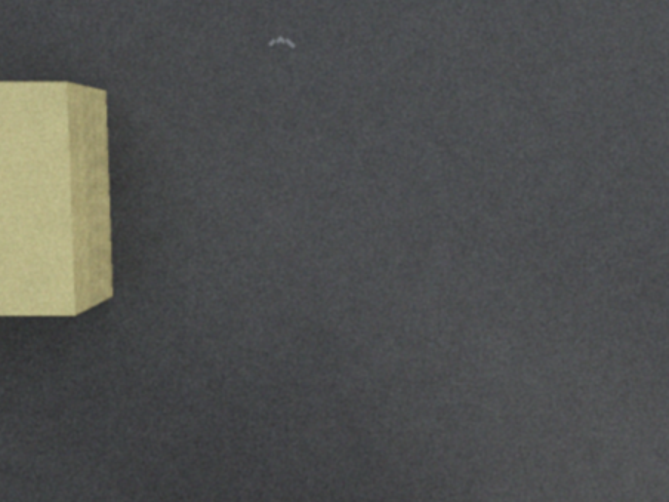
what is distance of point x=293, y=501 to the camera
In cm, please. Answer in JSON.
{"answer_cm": 13.5}
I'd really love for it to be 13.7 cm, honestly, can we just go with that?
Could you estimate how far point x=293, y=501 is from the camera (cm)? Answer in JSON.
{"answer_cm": 13.5}
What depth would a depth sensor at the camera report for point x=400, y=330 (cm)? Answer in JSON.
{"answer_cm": 13.2}
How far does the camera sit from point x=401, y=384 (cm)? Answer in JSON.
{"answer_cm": 13.3}
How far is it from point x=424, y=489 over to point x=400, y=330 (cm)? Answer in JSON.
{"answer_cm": 2}
